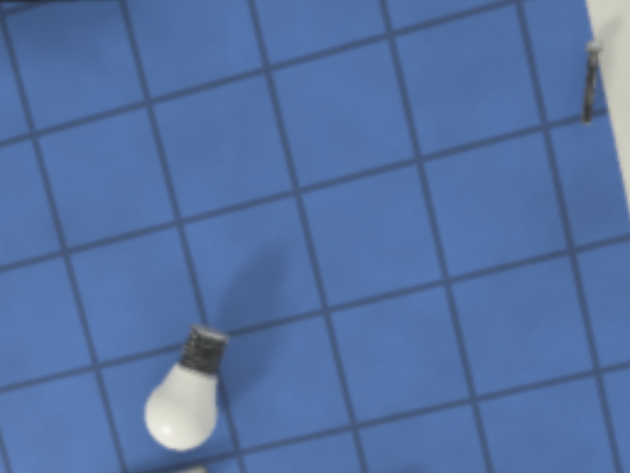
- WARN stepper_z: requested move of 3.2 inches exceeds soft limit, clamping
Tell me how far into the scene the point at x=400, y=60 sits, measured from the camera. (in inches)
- approx. 13.4 inches
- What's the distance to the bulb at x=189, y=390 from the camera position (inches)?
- approx. 12.4 inches
